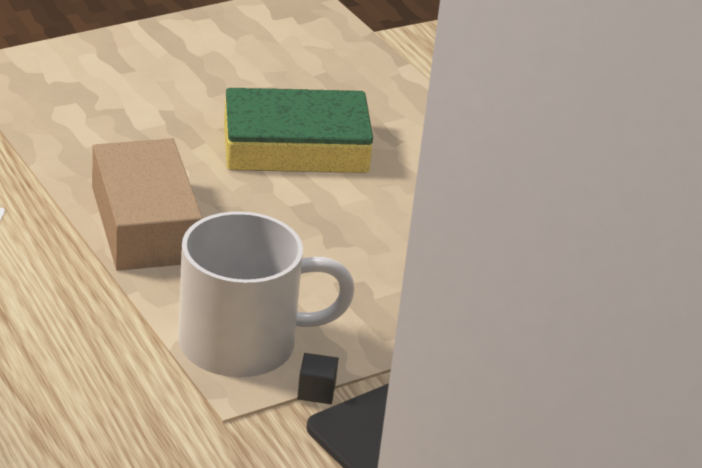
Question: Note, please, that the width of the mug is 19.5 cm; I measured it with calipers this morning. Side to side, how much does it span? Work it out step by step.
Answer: Actual size = 19.5 cm (from the question)
So the width is 19.5 cm.
